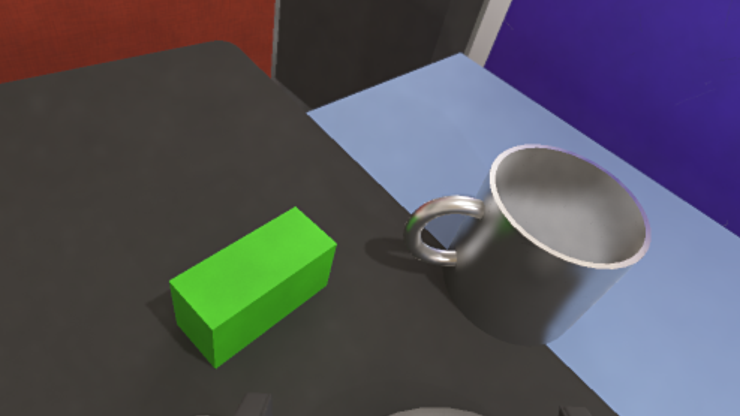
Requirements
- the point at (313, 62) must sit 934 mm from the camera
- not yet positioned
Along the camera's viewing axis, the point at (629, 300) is 327 mm out.
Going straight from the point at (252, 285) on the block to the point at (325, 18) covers 1355 mm.
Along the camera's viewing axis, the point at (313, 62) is 1569 mm out.
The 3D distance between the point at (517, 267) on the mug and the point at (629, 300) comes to 135 mm.
